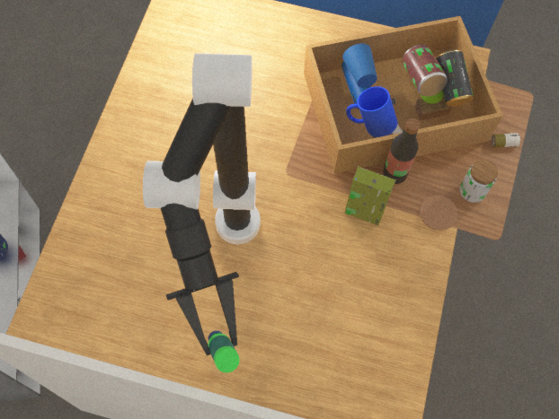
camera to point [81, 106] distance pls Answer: Around 9.1 feet
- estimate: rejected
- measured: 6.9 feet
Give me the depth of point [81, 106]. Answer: 6.9 feet
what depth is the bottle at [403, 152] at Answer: Around 4 feet
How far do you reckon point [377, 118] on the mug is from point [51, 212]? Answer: Around 3.5 feet
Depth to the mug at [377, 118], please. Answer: Around 4.2 feet
